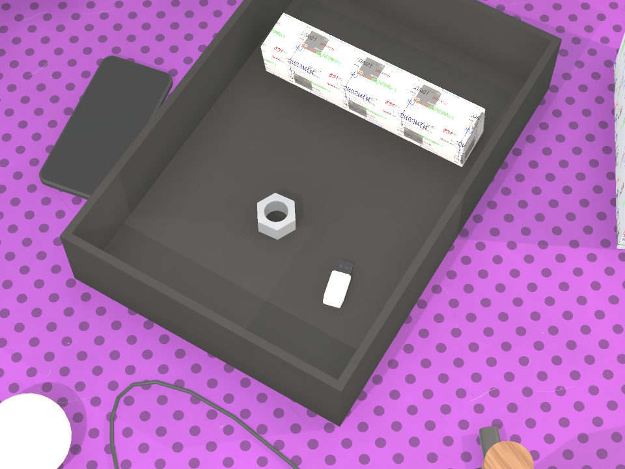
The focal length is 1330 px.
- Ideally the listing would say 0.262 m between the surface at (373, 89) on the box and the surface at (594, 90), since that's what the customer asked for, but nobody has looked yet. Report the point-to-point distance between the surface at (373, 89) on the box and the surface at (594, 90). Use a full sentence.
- The 3D distance between the surface at (373, 89) on the box and the surface at (594, 90) comes to 0.212 m.
